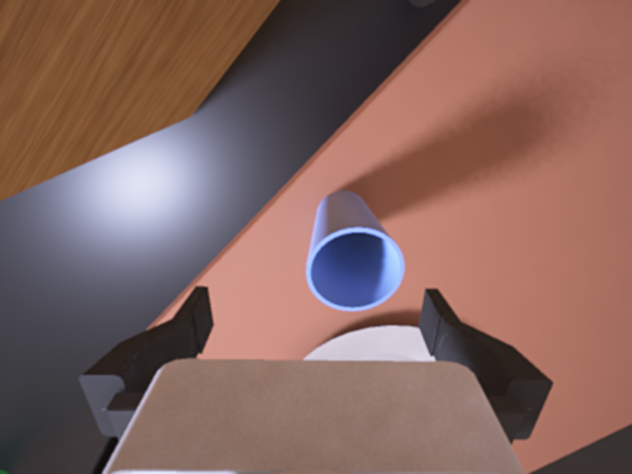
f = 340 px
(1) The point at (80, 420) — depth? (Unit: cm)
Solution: Roughly 177.7 centimeters.
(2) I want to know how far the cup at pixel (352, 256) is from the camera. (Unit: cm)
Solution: It's roughly 30.8 centimeters from the lens.
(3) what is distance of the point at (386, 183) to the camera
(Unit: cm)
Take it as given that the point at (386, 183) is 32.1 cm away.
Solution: No need to estimate: it's 32.1 centimeters.
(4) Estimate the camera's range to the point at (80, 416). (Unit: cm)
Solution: The camera is 176.5 centimeters from the point at (80, 416).
